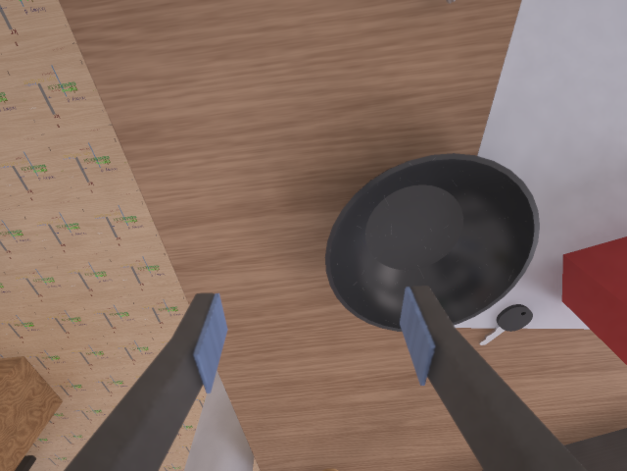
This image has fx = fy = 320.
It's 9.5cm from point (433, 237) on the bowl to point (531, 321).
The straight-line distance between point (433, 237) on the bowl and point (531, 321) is 9.5cm.
